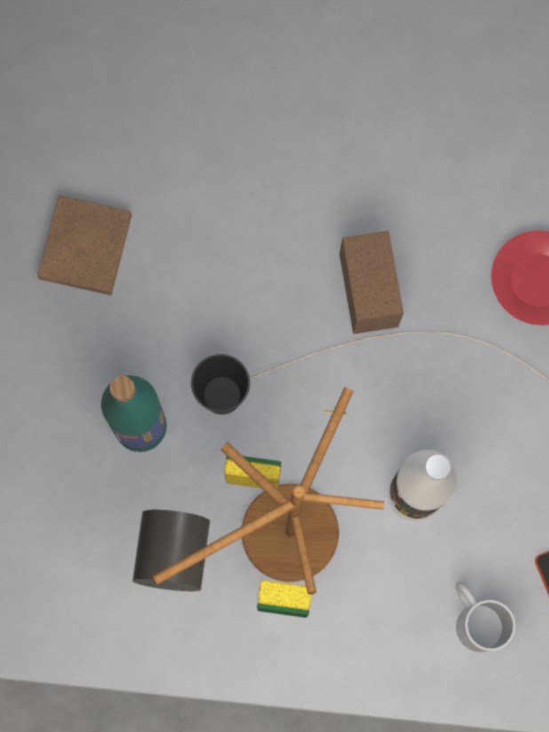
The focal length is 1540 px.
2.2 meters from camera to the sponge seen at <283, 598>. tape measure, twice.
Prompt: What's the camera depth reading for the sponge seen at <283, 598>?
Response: 2.2 meters

